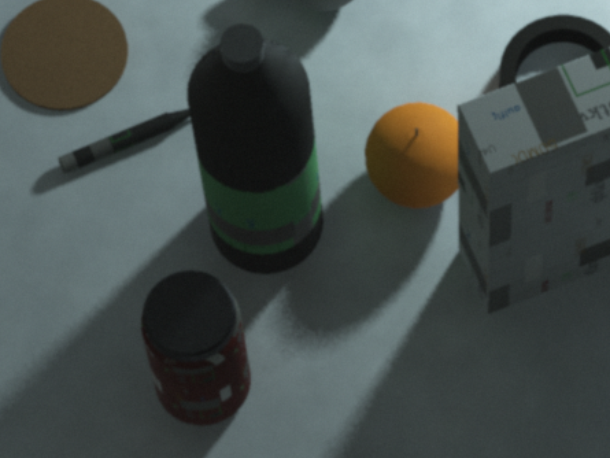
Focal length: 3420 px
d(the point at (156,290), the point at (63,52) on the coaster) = 0.31 meters
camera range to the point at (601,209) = 2.51 meters
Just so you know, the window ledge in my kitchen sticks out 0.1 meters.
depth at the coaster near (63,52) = 2.72 meters
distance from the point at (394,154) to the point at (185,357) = 0.25 meters
